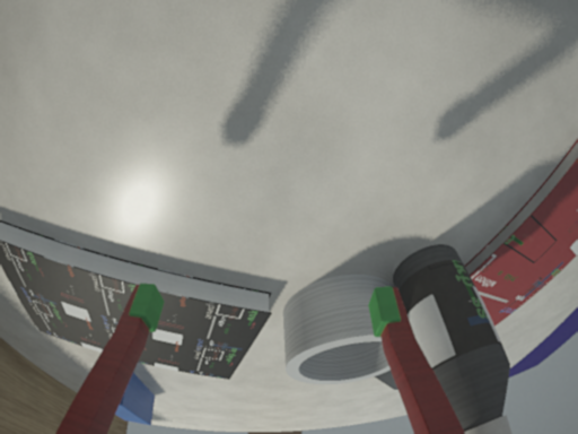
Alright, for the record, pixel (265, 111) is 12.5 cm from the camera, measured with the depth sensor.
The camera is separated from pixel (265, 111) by 12.5 cm.
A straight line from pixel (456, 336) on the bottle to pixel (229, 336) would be 16.2 cm long.
